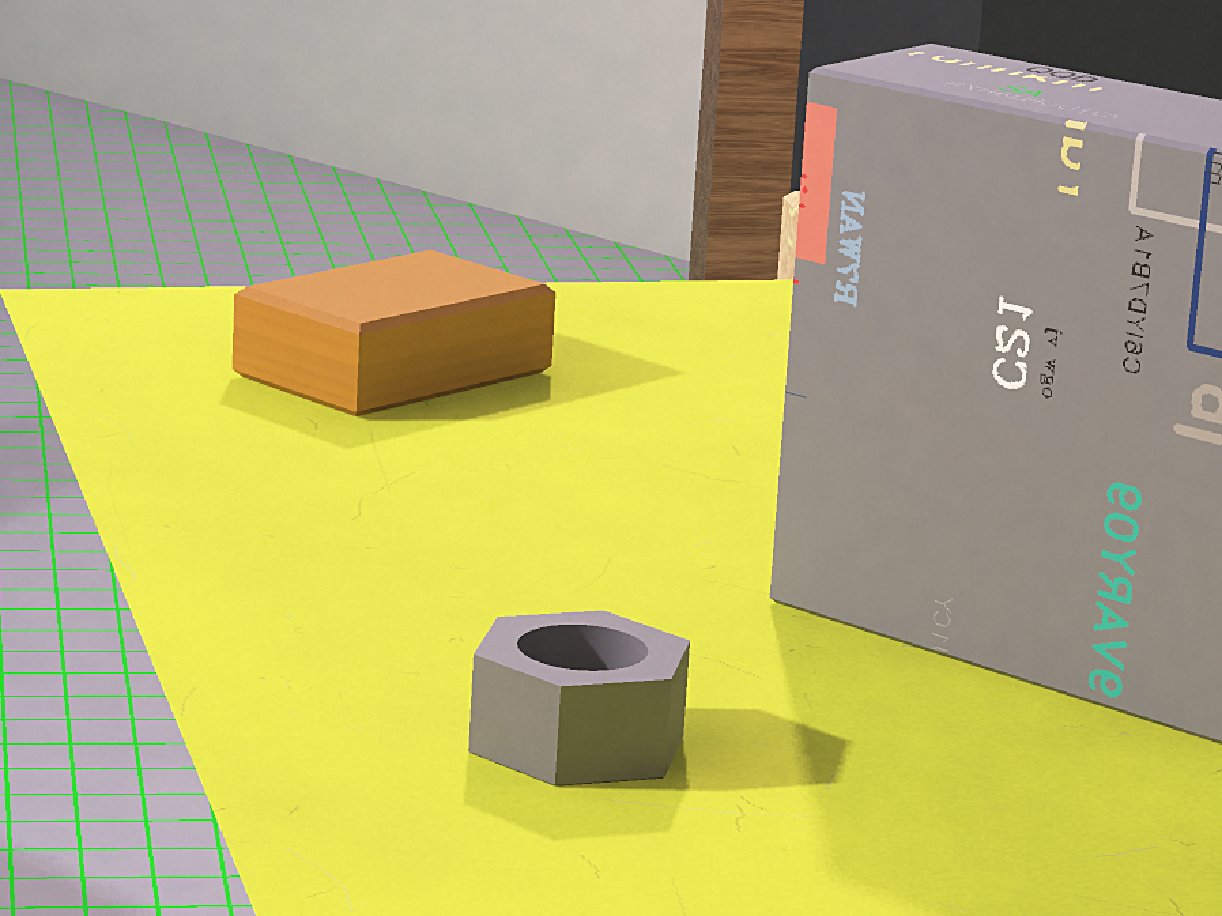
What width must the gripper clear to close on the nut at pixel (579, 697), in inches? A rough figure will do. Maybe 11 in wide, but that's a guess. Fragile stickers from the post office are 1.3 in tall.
Approx. 1 in.
